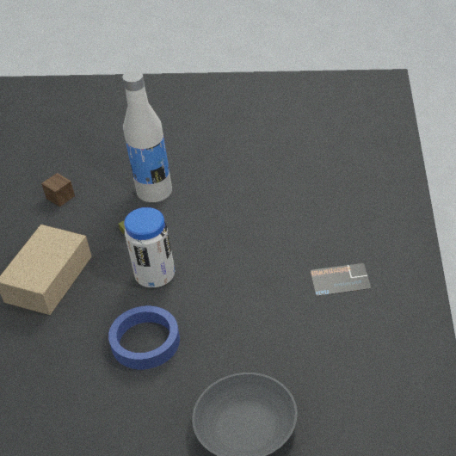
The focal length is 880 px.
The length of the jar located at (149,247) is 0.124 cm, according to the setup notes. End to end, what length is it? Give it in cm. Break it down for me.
0.124 cm can't be right, so I'll go by the picture.
Distance from the camera ≈ 131.8 cm
Endpoints: (141, 208), (157, 286)
Apparent size = √((157 − 141)² + (286 − 208)²) = 80 px
Actual size = distance from the camera × apparent size / focal length = 131.8 × 80 / 880 = 12.0 cm
